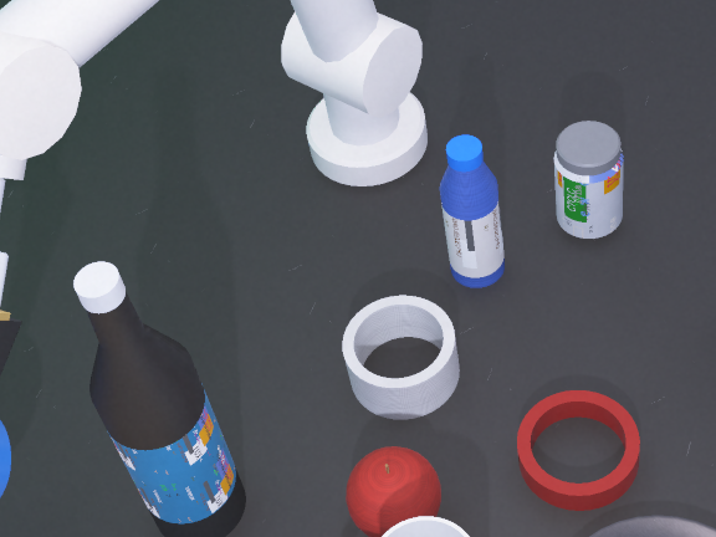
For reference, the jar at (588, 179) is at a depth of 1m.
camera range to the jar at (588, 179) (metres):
1
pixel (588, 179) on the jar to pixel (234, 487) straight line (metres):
0.336
